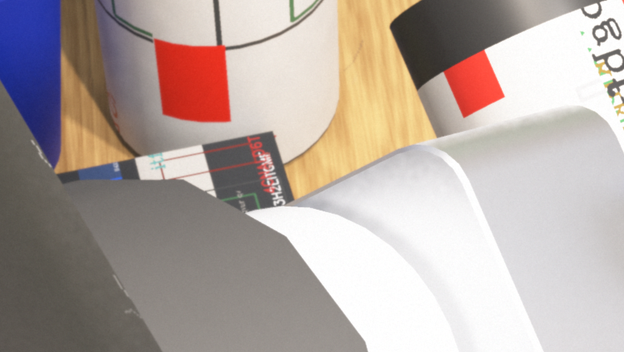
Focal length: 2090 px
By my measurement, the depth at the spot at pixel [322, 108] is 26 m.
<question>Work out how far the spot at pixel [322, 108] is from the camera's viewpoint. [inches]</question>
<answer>It looks closer to 25.7 inches, so I'd double-check that 26 m.</answer>
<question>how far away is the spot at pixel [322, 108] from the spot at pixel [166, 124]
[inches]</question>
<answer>That's roughly 2 inches.</answer>
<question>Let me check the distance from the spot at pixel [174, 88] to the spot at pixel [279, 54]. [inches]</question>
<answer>Around 1.3 inches, point to point.</answer>
